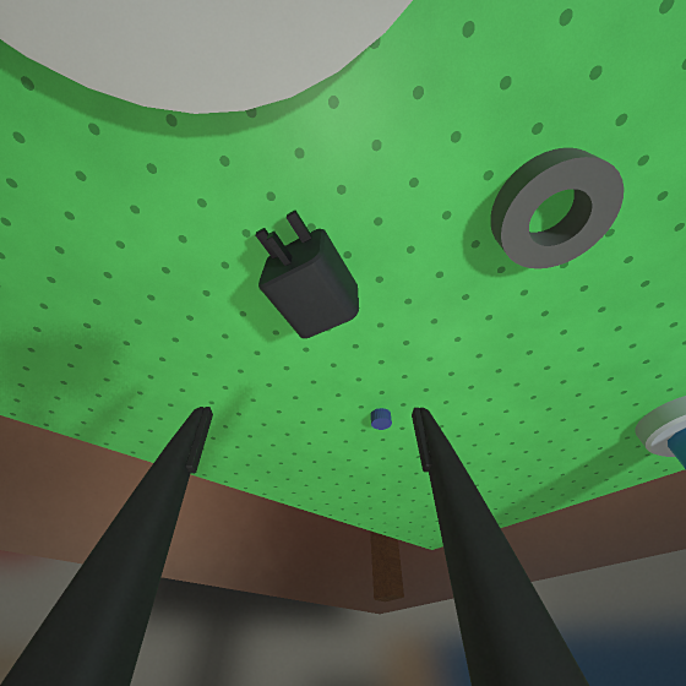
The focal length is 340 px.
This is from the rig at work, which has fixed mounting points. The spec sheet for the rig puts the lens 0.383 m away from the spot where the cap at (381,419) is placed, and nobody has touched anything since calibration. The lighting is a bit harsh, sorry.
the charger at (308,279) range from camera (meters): 0.218
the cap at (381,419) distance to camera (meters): 0.383
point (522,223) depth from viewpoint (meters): 0.22
